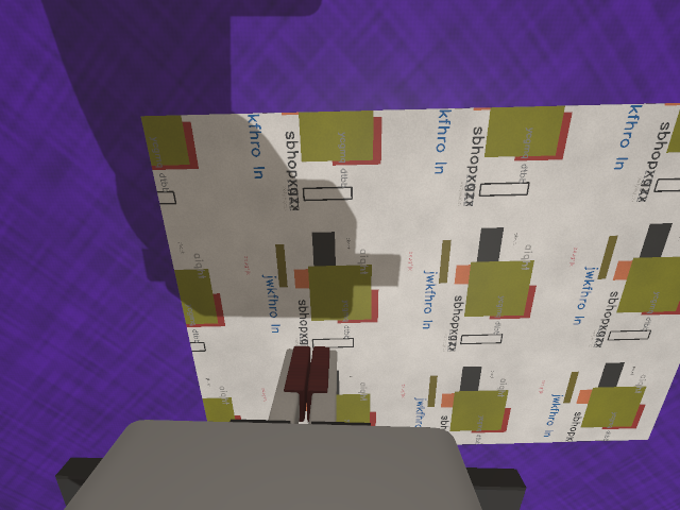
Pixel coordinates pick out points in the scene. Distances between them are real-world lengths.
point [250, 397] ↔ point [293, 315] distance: 67 mm
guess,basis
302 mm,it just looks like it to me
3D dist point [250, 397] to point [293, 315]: 67 mm
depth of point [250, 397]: 200 mm
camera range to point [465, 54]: 138 mm
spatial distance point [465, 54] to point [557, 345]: 169 mm
